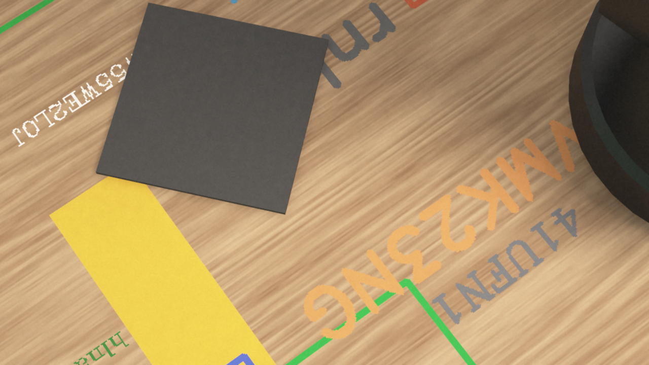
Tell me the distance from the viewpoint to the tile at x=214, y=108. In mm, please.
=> Roughly 537 mm.
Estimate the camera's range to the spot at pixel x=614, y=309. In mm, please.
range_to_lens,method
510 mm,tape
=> 510 mm.
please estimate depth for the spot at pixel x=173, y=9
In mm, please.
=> Roughly 556 mm.
